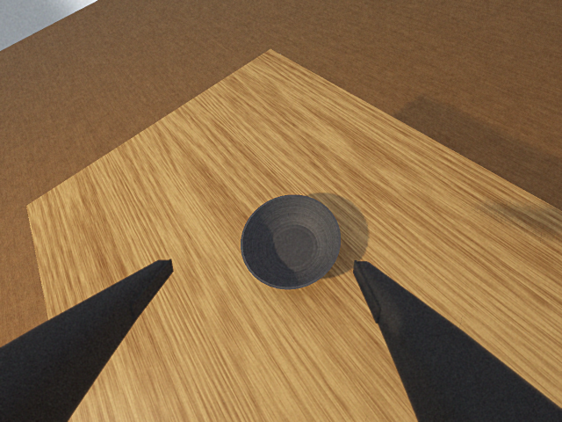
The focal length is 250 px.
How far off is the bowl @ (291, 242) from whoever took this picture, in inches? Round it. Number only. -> 14
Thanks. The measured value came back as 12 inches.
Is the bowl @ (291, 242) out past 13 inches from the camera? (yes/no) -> no
